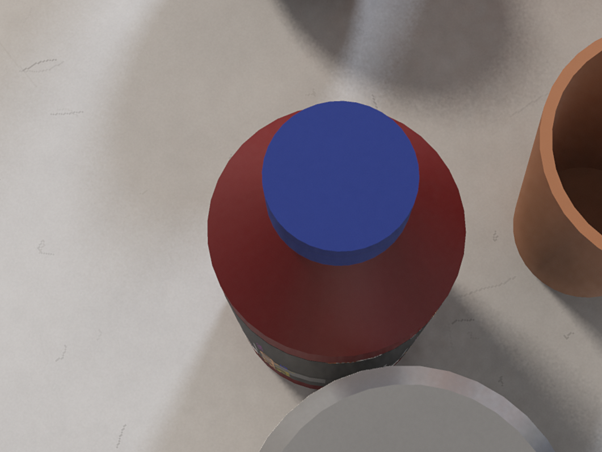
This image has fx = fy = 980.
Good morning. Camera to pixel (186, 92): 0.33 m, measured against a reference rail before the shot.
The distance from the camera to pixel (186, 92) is 0.33 m.
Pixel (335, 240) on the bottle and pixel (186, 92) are 0.163 m apart.
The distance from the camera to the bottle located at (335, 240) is 0.181 m.
